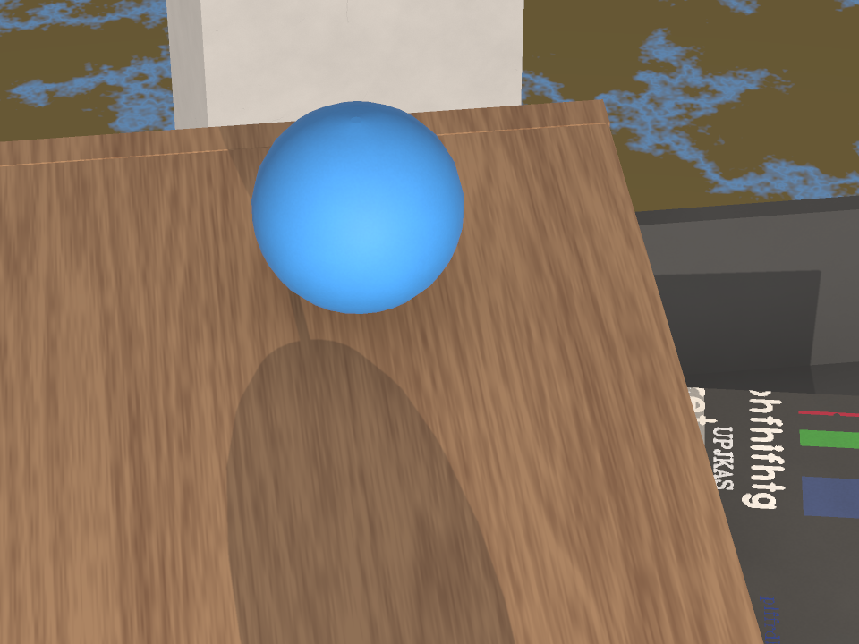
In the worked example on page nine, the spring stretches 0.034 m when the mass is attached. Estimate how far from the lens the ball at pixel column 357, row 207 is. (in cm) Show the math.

Physical span ≈ 6.5 cm
Edges: (251, 207), (463, 207)
Span in pixels = 463 - 251 = 212 px
Focal length ≈ 2710 px
Depth = focal length × physical span / span in pixels = 2710 × 6.5 / 212 = 83.1 cm
